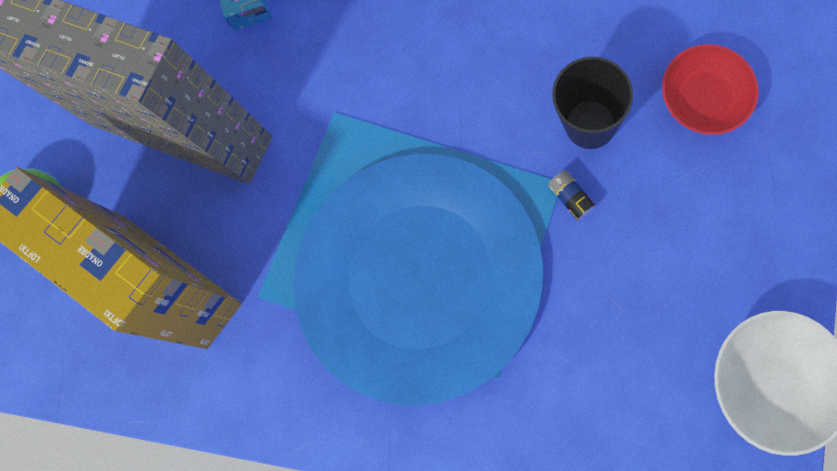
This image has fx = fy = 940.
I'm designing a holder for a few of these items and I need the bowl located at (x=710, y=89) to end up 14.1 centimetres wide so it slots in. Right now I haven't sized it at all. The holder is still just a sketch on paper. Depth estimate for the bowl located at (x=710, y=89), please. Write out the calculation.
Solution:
Actual span ≈ 10.4 cm
Endpoints: (662, 89), (757, 89)
Span in pixels = 757 - 662 = 95 px
Distance = focal length · actual span / span in pixels = 940 · 10.4 / 95 = 102.9 cm
